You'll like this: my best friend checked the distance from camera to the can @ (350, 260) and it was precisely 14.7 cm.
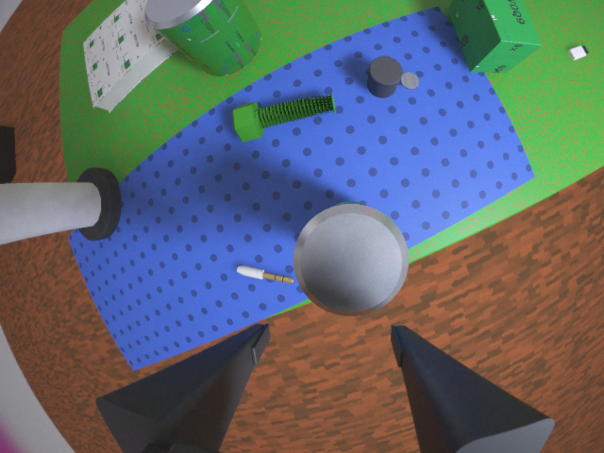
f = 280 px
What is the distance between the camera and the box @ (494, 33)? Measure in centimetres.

18.5

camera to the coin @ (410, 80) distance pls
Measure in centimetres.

27.8

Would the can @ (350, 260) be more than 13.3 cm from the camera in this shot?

yes

